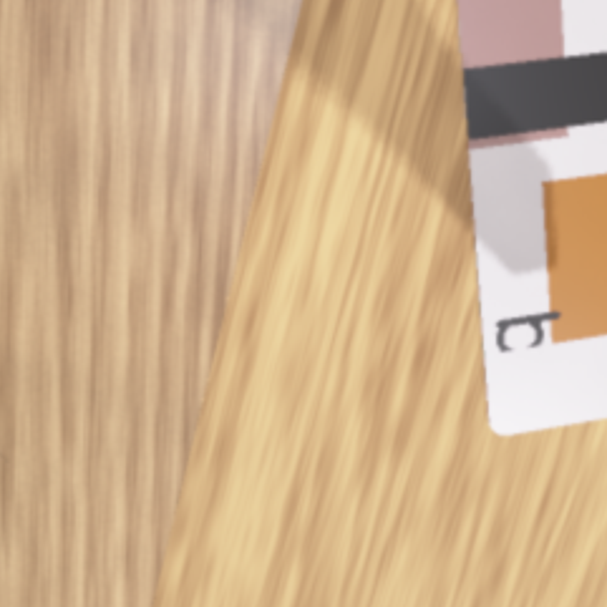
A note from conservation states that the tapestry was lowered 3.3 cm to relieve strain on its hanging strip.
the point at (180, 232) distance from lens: 14.8 cm.
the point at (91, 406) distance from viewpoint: 15.8 cm.
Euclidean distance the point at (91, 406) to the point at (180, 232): 3.5 cm.
